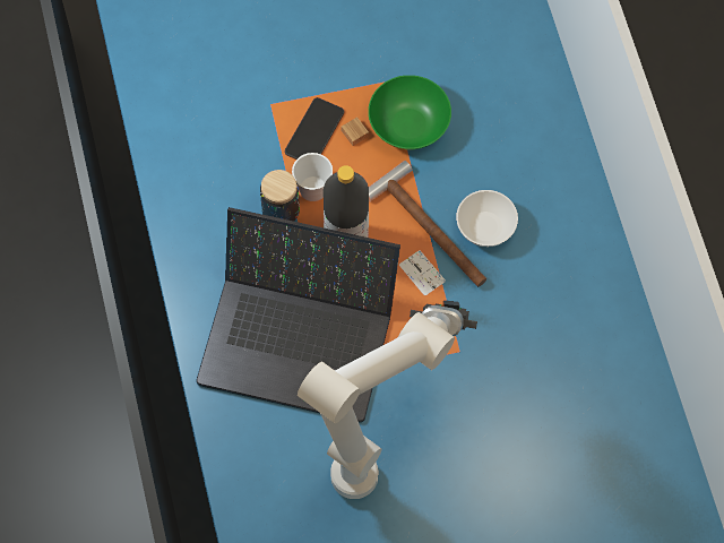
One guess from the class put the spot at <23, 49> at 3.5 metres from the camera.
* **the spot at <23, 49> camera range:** 4.8 metres
